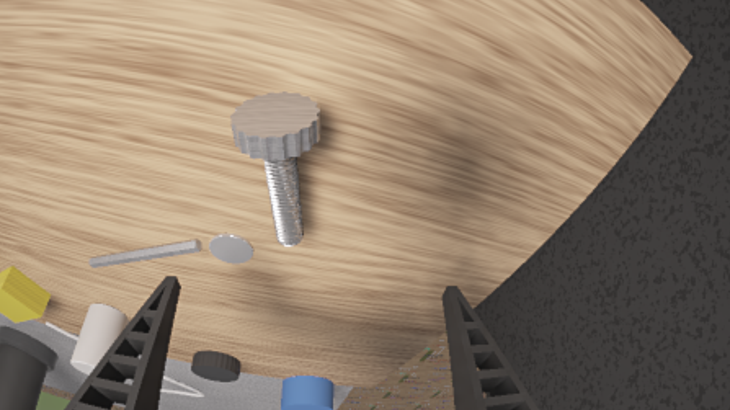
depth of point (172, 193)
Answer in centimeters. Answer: Point (172, 193) sits about 15.3 cm away.
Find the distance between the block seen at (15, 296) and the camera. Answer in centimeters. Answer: Maybe 18.1 cm.
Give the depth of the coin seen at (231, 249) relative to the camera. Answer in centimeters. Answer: It's roughly 18 cm from the lens.
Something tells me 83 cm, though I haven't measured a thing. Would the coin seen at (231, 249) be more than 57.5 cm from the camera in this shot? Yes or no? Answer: no
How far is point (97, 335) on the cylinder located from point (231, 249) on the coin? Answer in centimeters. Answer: About 14 cm.
